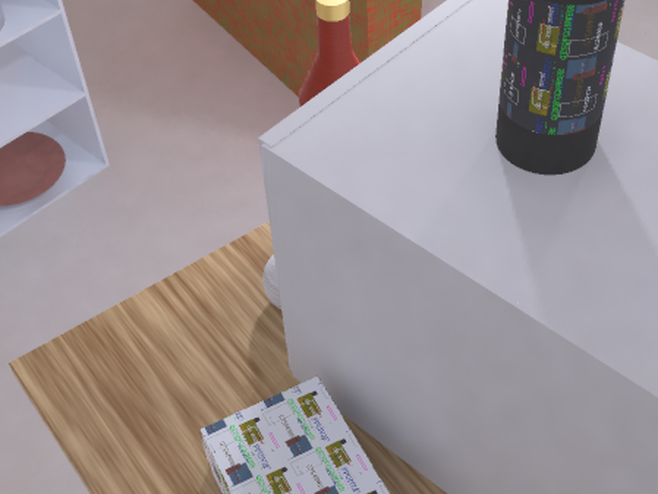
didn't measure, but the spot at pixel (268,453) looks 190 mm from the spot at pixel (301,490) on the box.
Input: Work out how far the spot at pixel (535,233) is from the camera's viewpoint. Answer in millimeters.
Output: 729 mm
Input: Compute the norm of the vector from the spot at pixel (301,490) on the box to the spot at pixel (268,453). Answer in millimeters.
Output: 46 mm
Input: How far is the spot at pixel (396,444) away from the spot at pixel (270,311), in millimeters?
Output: 213 mm
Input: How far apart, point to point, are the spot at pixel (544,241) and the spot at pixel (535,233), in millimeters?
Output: 9 mm
